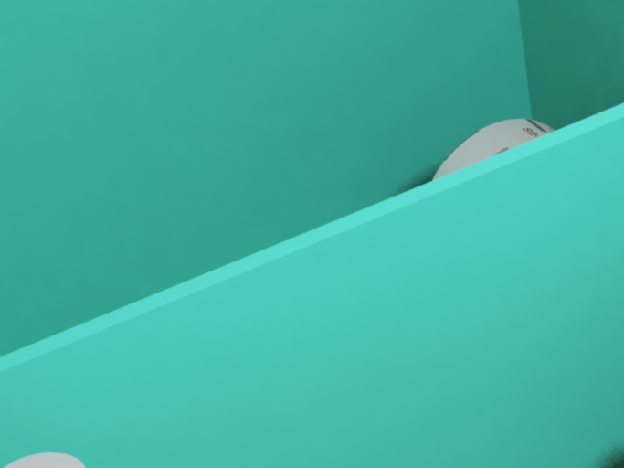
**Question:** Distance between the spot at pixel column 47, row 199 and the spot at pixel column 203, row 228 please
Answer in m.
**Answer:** 0.08

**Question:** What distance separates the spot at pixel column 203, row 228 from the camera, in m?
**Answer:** 1.57

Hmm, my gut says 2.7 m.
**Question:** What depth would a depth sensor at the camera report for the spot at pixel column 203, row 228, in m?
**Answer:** 1.57

